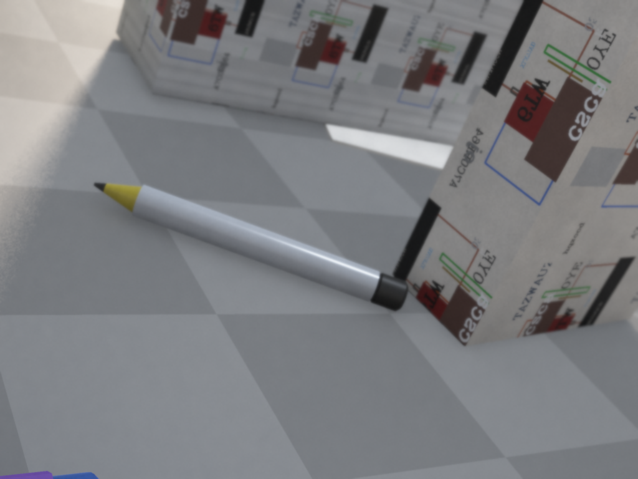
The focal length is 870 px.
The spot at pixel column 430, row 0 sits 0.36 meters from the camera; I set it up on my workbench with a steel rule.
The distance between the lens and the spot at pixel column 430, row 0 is 0.36 meters.
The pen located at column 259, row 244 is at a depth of 0.251 meters.
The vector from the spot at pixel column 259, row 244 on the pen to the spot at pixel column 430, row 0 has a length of 0.161 meters.
